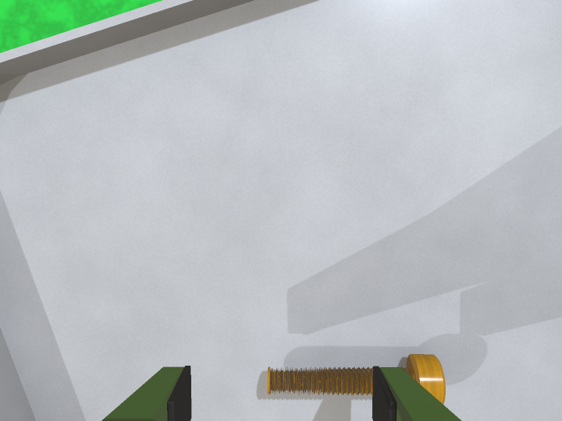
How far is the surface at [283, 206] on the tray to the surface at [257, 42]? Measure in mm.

That's roughly 59 millimeters.

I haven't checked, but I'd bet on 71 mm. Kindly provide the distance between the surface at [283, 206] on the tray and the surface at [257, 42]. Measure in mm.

I'd say 59 millimeters.

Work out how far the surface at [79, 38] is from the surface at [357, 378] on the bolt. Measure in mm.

Around 149 millimeters.

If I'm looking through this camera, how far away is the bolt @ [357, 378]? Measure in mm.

I'd estimate 163 millimeters.

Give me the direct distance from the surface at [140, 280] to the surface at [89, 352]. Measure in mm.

They're about 35 millimeters apart.

